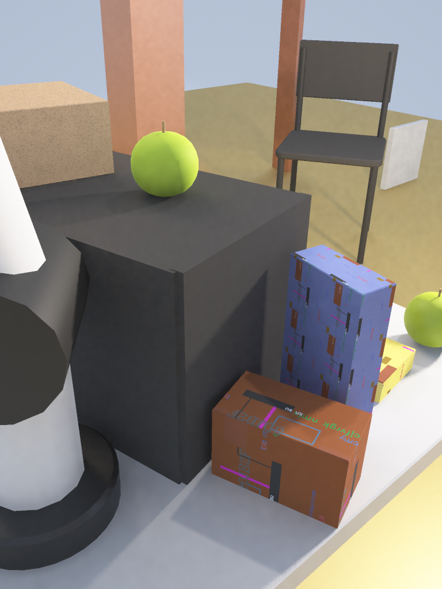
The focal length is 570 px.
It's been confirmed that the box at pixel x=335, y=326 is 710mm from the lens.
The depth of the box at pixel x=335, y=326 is 710mm.
